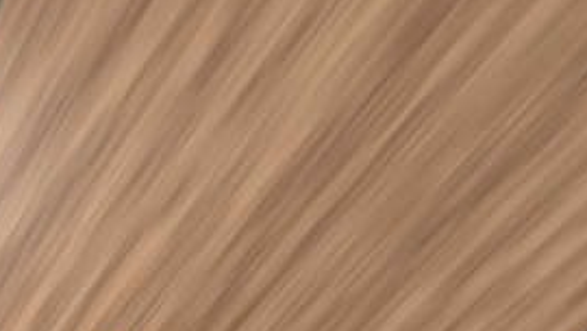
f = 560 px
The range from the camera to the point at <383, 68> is 15.9 cm.
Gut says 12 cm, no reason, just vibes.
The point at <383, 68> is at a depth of 15.9 cm.
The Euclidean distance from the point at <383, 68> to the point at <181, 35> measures 6 cm.
